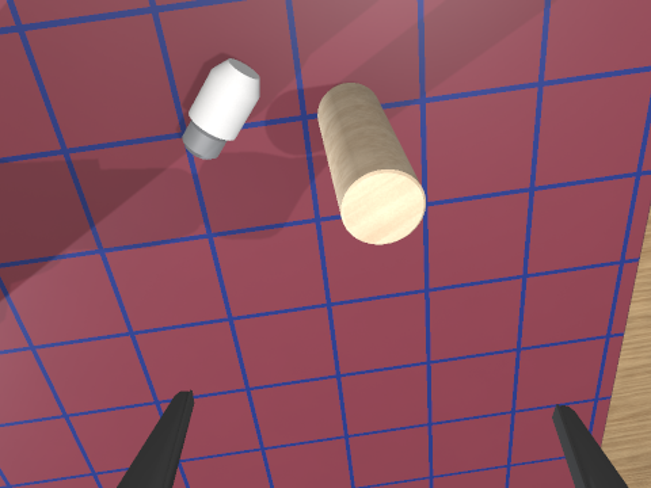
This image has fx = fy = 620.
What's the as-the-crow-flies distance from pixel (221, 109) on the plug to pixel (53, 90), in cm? 7.4 centimetres
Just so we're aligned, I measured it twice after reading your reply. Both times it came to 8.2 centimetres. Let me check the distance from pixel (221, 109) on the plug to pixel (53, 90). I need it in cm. 8.2 centimetres
